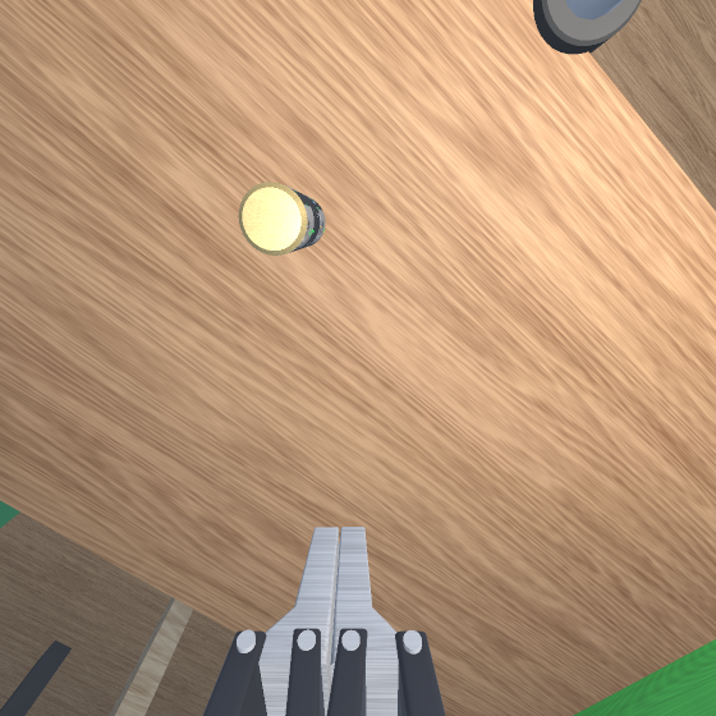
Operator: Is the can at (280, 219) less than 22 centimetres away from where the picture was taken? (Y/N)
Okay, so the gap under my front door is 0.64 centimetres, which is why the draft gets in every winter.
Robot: N.
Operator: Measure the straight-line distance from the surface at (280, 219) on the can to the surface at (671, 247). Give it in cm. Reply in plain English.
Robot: A string stretched from the surface at (280, 219) on the can to the surface at (671, 247) would measure 42 centimetres.
